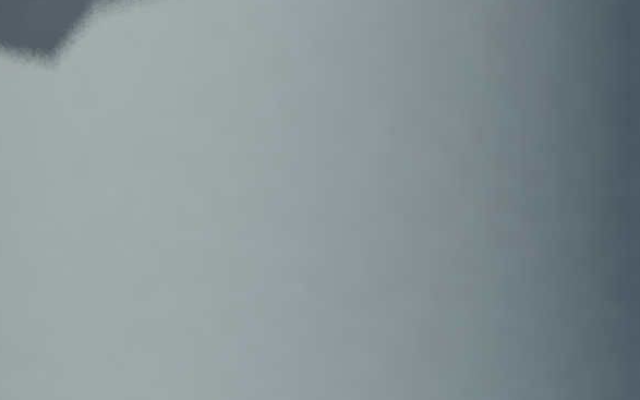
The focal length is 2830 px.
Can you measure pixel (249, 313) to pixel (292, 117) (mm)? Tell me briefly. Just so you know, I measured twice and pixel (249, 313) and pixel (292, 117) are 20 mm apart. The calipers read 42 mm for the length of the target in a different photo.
20 mm, as you mentioned.

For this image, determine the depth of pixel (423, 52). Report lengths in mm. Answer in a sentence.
That's 262 mm.

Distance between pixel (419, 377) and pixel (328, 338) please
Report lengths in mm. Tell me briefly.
Straight line: 10 mm.

